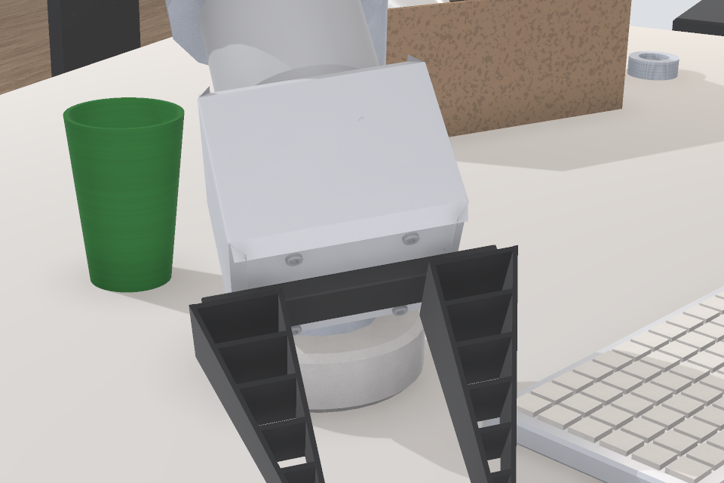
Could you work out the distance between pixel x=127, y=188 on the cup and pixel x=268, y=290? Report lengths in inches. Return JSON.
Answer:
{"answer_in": 19.2}
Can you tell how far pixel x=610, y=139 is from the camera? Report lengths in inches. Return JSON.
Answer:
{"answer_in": 49.4}
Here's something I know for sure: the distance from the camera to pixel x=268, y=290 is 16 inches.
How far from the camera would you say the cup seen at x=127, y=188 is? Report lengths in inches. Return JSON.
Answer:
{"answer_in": 34.5}
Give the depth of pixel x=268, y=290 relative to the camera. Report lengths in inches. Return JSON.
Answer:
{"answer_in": 16}
